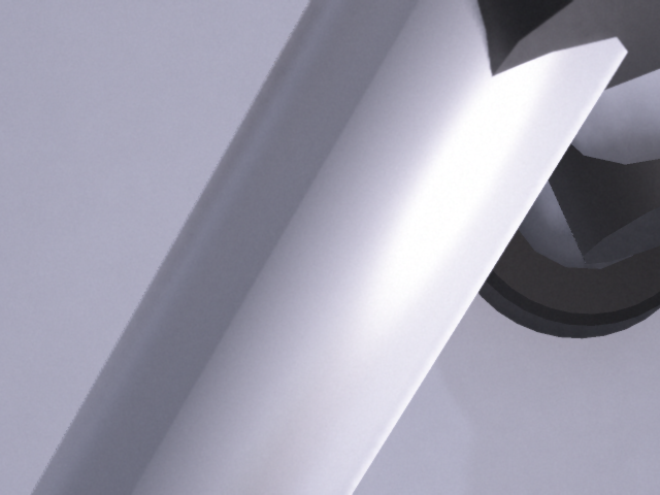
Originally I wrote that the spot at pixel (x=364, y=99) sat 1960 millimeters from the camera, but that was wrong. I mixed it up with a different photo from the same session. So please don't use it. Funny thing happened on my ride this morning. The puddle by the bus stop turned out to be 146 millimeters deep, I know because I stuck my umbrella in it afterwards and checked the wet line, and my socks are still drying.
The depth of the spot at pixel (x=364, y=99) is 341 millimeters.
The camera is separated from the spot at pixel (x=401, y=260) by 349 millimeters.
